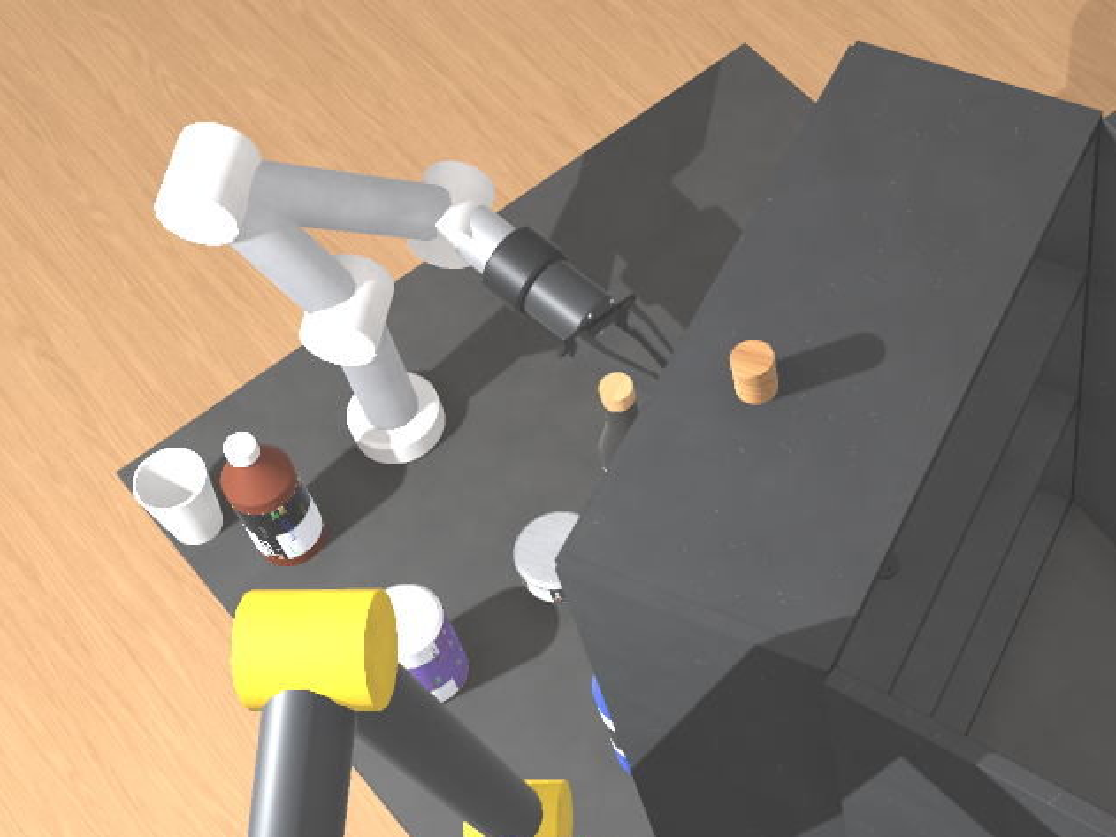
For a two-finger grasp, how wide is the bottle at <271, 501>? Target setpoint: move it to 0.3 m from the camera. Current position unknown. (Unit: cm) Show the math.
Distance from the camera ≈ 191.9 cm
Endpoints: (240, 516), (300, 479)
Apparent span = sqrt((300 - 240)^2 + (516 - 479)^2) = 70 px
Focal length ≈ 2070 px
Physical span = distance from the camera * apparent span / focal length = 191.9 * 70 / 2070 = 6.5 cm
